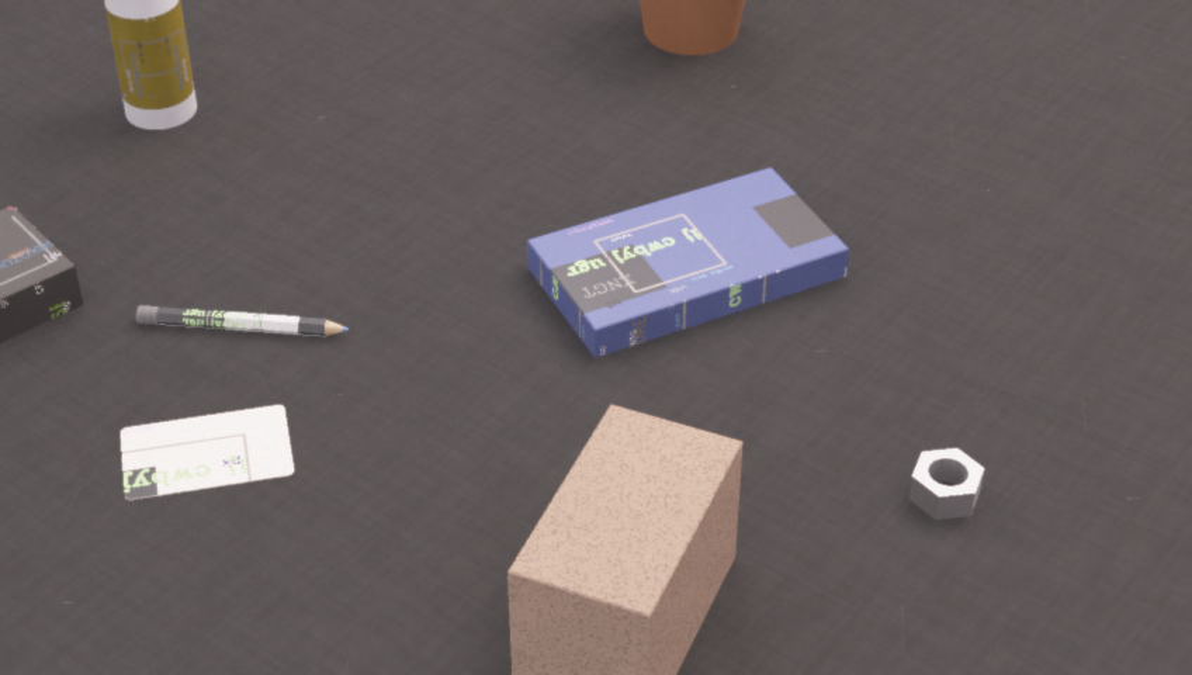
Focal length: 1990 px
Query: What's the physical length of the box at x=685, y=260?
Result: That's around 16.4 cm.
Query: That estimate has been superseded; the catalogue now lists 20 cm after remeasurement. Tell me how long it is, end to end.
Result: 20 cm.
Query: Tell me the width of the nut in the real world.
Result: 4 cm wide.
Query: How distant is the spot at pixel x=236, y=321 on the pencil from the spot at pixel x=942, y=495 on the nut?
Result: 48.7 cm
